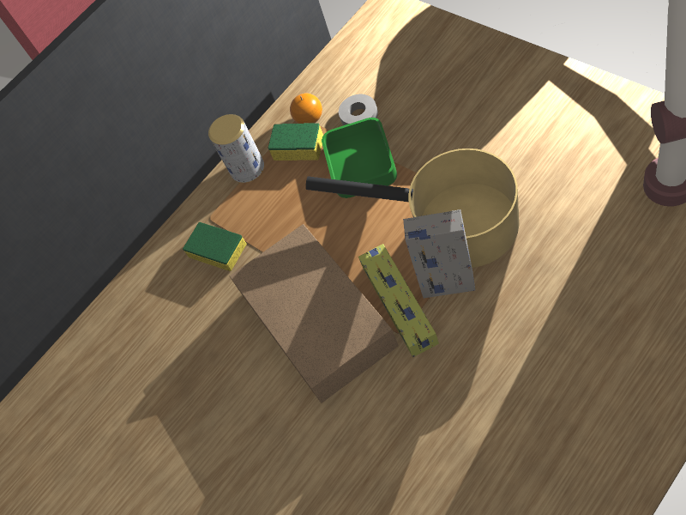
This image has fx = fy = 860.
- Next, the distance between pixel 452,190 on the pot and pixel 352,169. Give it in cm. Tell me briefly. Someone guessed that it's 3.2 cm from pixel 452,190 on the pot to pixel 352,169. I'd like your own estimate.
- A string stretched from pixel 452,190 on the pot to pixel 352,169 would measure 18.7 cm.
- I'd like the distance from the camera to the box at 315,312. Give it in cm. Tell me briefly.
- Seen from the camera, the box at 315,312 lies at a depth of 132.7 cm.
